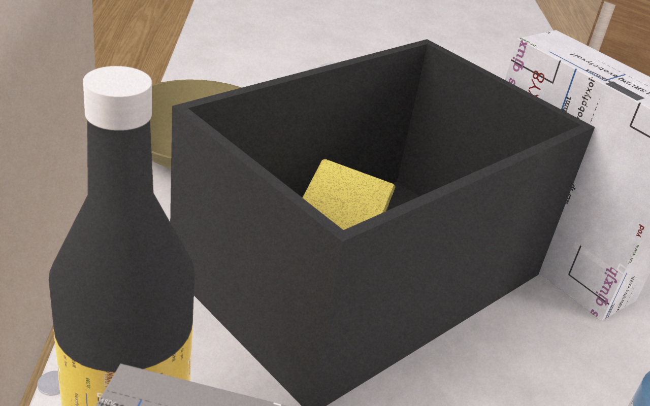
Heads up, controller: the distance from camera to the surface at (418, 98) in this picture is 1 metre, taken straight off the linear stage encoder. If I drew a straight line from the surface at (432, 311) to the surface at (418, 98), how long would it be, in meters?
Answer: Straight line: 0.323 metres.
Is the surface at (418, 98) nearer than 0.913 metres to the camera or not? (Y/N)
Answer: N
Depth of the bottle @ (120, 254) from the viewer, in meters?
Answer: Depth: 0.469 metres.
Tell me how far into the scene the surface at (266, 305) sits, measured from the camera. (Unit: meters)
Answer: The depth is 0.73 metres.
